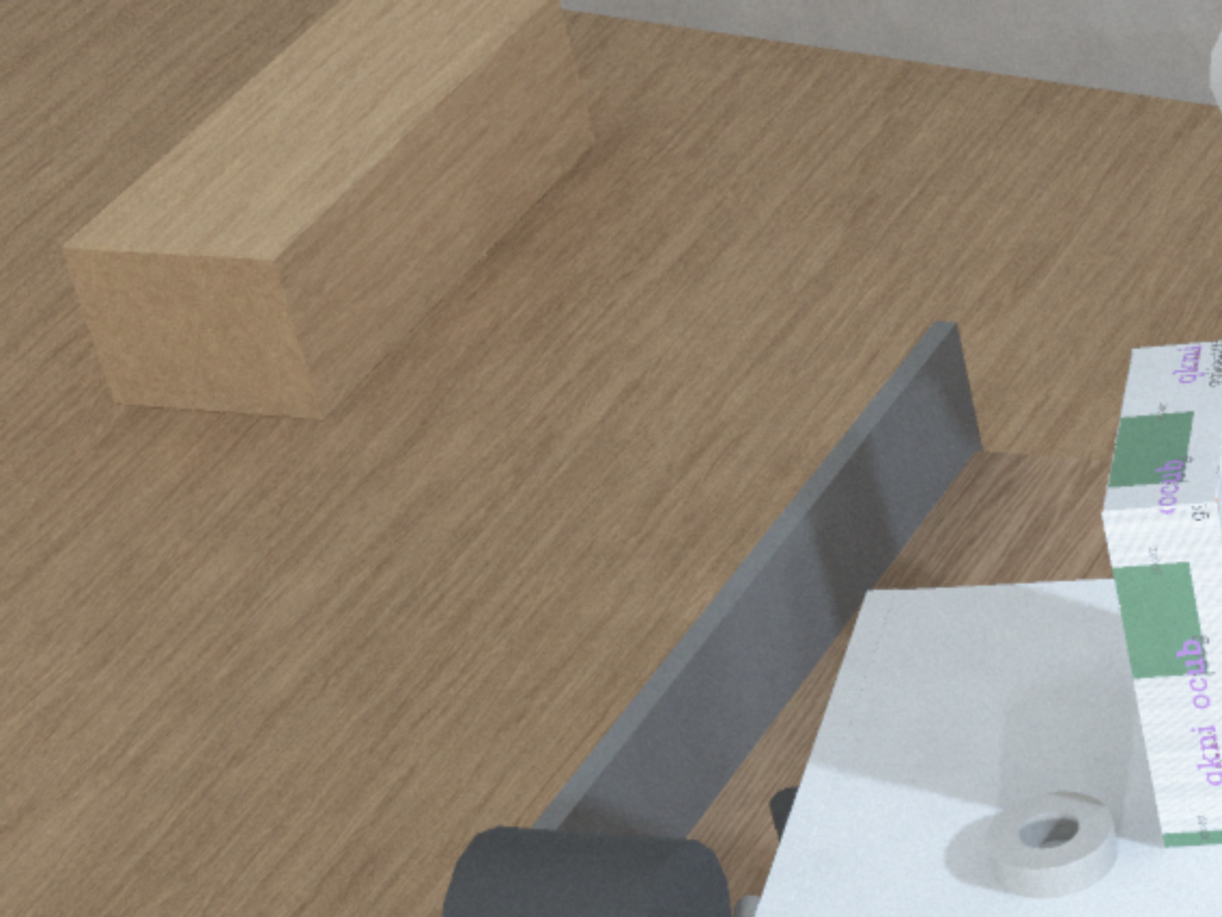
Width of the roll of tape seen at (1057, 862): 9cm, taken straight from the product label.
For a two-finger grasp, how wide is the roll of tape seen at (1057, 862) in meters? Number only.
0.09
